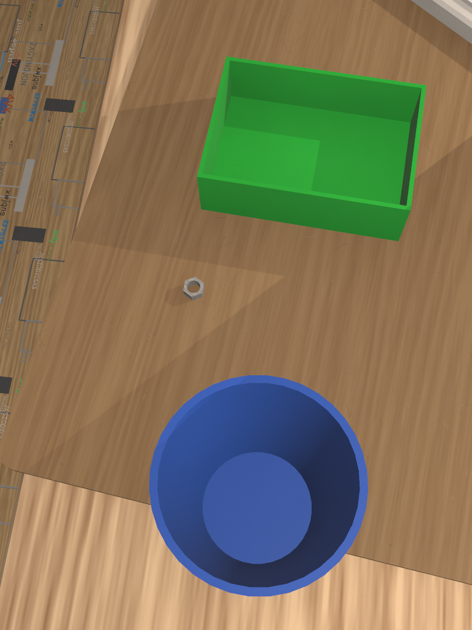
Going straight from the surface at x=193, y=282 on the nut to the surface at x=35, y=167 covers 1.164 metres.
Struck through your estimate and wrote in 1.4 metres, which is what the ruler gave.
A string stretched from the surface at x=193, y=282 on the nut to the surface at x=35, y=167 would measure 1.4 metres.
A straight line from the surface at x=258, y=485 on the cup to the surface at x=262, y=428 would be 0.042 metres long.
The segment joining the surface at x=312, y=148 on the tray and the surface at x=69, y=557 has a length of 0.29 metres.
